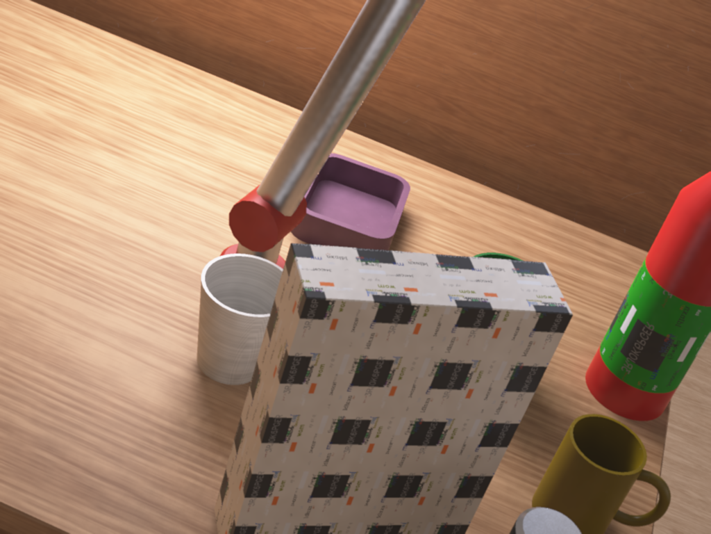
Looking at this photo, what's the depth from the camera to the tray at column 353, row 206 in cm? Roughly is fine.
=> 133 cm
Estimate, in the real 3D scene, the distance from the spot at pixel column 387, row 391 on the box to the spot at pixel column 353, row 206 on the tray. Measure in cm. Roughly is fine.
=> 55 cm
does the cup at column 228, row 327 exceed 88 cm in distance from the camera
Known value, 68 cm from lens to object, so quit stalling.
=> no
